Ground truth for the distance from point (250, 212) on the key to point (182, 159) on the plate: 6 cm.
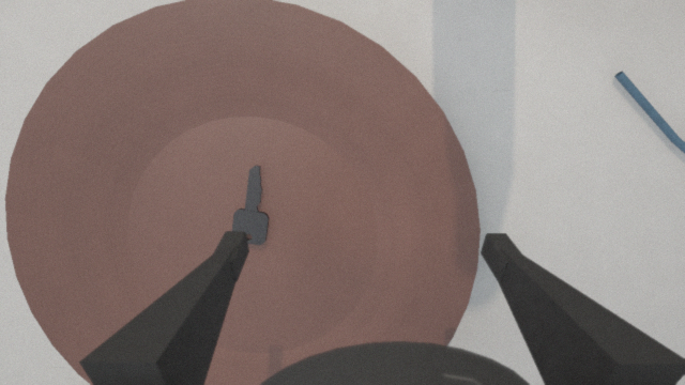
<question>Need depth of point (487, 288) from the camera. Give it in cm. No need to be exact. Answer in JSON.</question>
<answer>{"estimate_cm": 24}</answer>
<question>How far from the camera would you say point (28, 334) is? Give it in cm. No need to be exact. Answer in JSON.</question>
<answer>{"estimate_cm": 25}</answer>
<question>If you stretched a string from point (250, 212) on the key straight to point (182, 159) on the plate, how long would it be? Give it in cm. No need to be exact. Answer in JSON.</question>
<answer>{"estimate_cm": 6}</answer>
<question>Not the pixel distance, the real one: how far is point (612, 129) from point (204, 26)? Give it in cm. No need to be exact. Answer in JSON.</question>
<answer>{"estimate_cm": 28}</answer>
